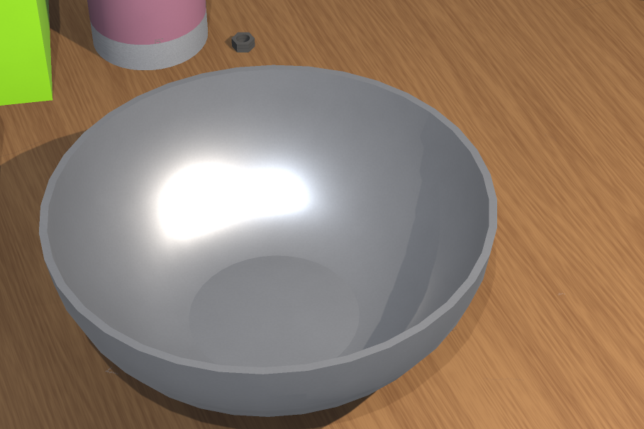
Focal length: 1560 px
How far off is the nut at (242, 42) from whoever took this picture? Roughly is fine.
0.75 m.
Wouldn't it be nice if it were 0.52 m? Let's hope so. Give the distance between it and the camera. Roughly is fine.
0.75 m.
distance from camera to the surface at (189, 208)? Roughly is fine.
0.64 m.
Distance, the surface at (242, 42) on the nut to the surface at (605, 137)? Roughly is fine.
0.18 m.
